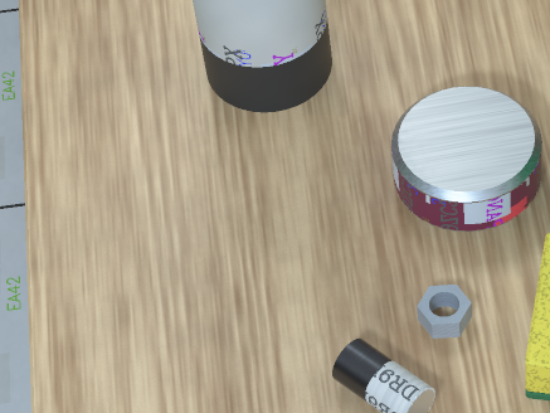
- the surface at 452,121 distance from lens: 114.7 centimetres
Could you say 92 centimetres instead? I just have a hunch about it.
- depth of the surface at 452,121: 114.7 centimetres
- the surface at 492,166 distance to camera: 112.4 centimetres
